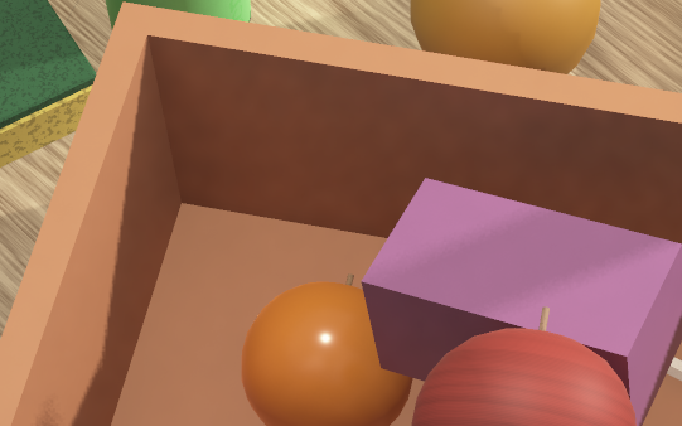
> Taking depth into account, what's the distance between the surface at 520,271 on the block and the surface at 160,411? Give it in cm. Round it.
18 centimeters
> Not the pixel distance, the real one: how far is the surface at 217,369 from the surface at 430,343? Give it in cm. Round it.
12 centimeters
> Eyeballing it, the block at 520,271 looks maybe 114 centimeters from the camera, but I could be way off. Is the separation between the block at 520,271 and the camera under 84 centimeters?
Yes
